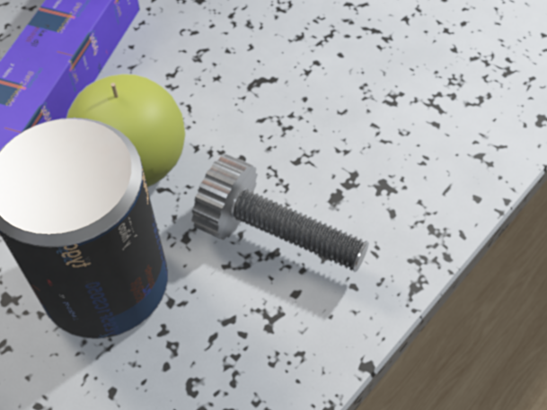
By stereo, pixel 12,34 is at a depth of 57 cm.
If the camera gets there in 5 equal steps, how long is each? 11.4 cm.
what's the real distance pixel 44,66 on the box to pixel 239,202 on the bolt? 16.3 cm.
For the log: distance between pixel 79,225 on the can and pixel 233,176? 11.6 cm.
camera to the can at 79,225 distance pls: 34.7 cm.
